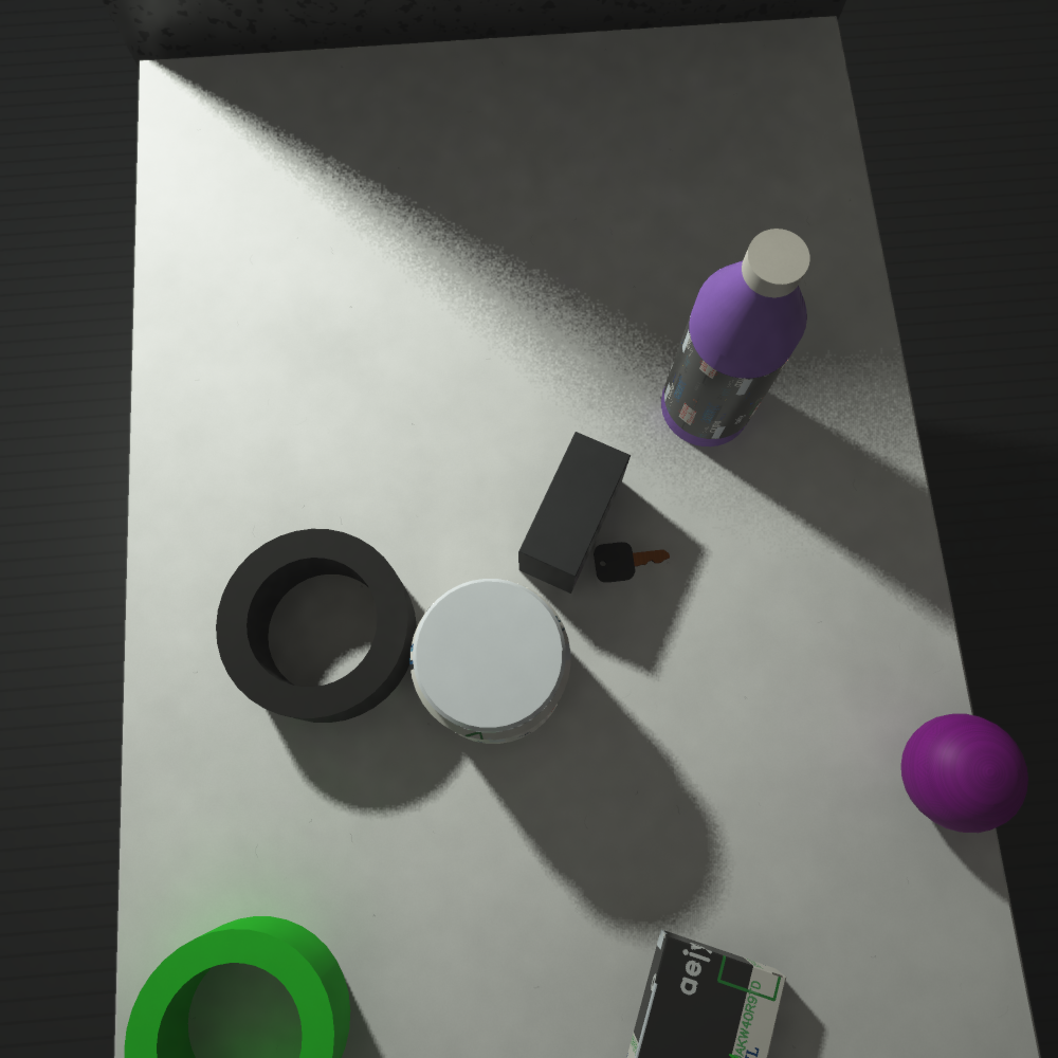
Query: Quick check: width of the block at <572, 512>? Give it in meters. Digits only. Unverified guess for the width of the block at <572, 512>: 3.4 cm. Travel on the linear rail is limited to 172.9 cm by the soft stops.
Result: 0.038
